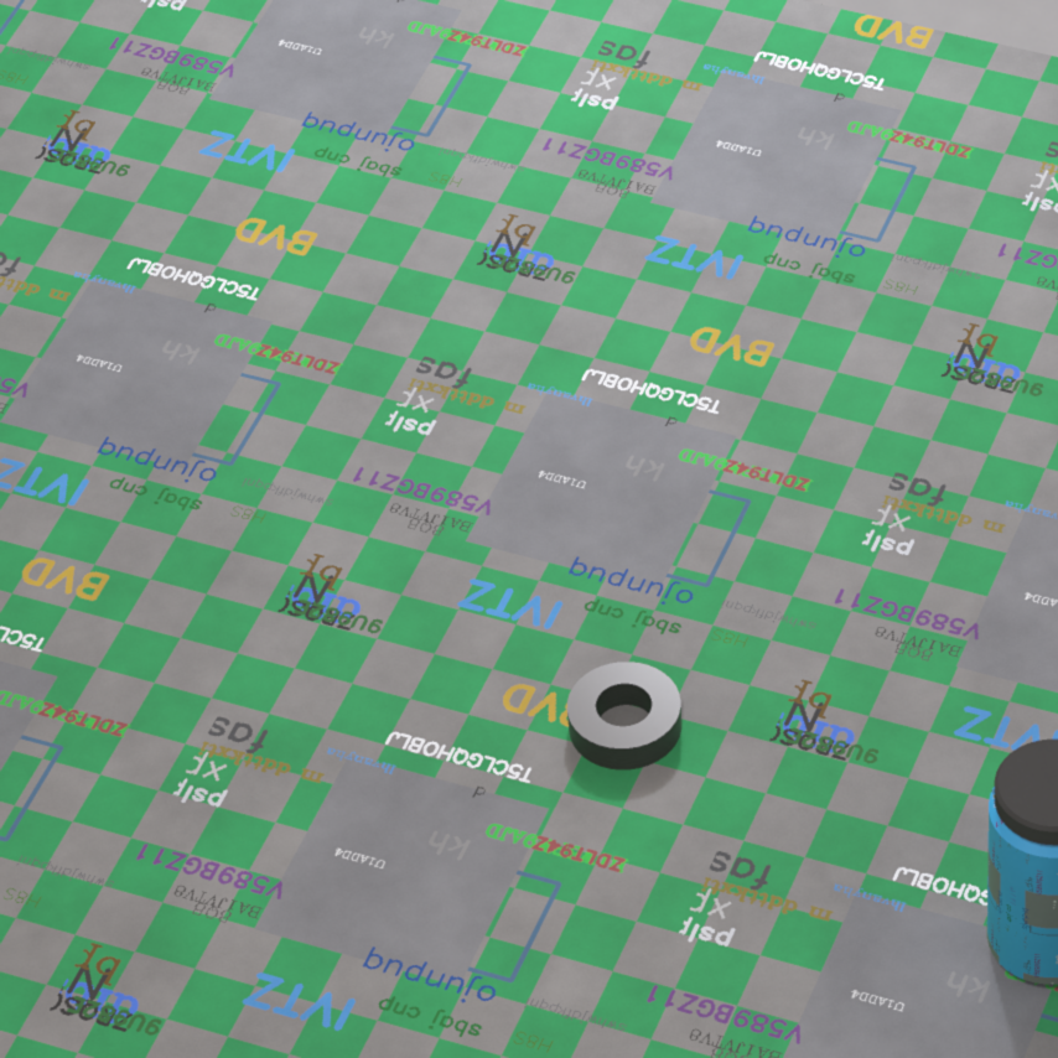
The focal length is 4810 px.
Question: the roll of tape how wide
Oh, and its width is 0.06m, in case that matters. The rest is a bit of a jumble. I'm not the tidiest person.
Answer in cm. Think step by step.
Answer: Actual span = 6.0 cm (as stated)
Answer: 6.0 cm
